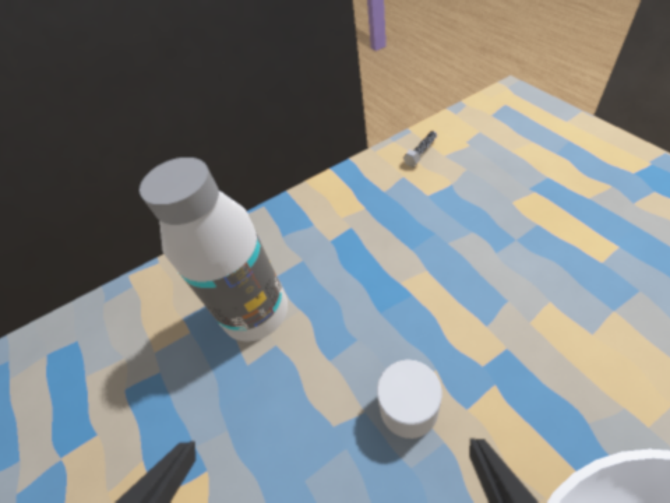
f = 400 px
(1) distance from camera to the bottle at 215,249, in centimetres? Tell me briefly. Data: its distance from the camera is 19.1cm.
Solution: That's 19.1cm.
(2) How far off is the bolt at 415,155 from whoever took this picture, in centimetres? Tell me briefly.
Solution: The depth is 32.4cm.
